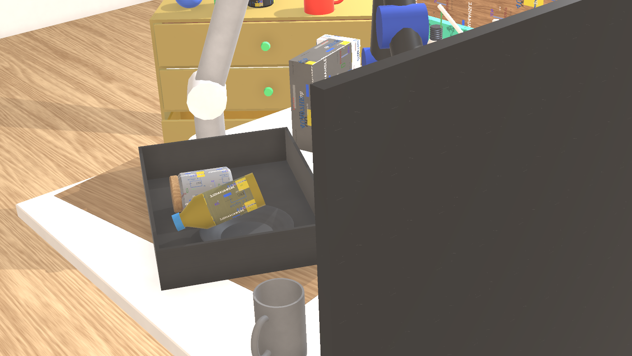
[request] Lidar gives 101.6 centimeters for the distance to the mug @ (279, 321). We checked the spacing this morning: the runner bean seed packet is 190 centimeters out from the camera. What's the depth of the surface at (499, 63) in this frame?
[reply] around 80.9 centimeters
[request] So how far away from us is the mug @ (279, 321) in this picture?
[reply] 101.6 centimeters
